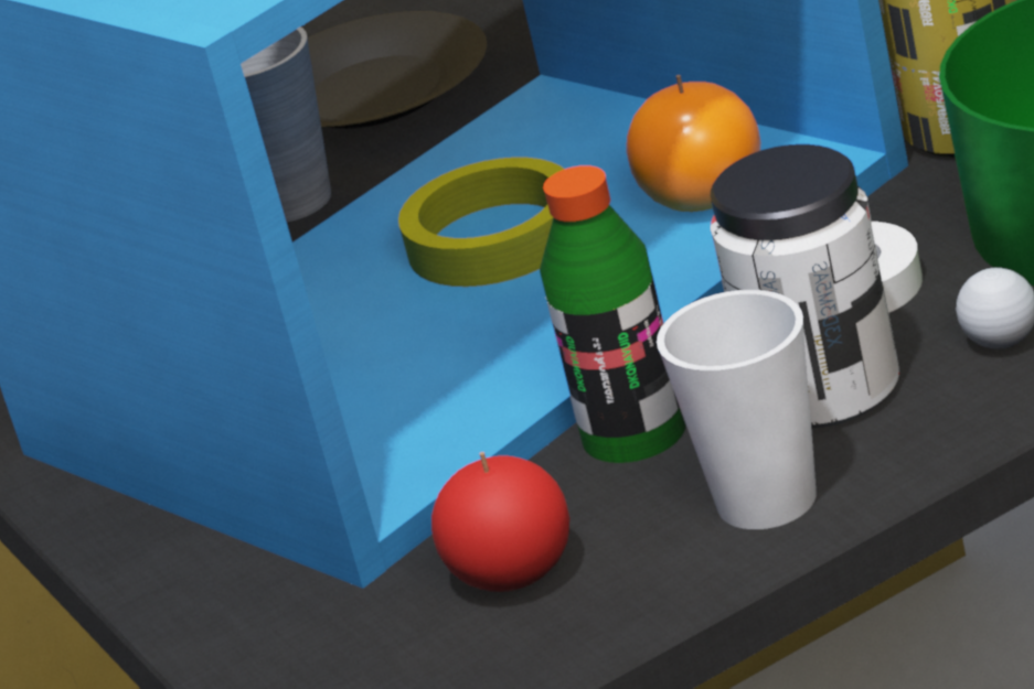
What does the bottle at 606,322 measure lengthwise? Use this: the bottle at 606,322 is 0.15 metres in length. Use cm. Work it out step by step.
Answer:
True size ≈ 15.0 cm (given)
So the length is 15.0 cm.
